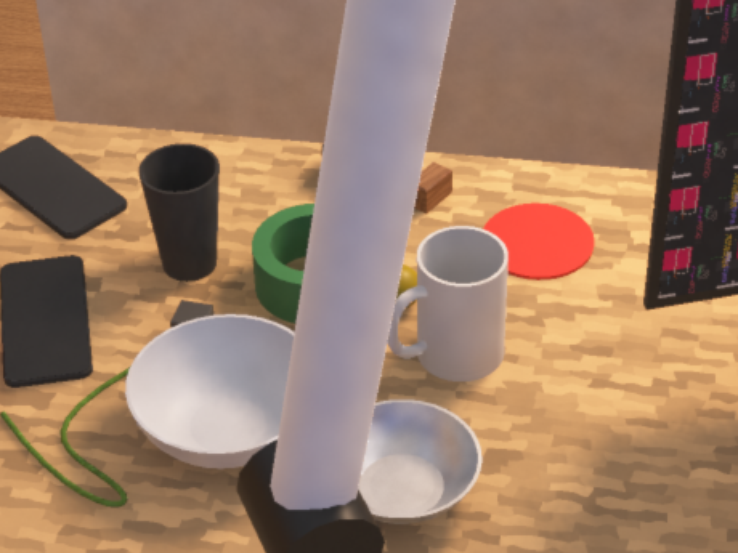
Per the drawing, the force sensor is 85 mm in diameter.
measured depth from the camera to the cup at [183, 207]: 1596 mm.
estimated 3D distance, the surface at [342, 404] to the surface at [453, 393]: 438 mm.
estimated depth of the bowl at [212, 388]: 1556 mm.
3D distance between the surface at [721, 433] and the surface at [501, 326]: 198 mm.
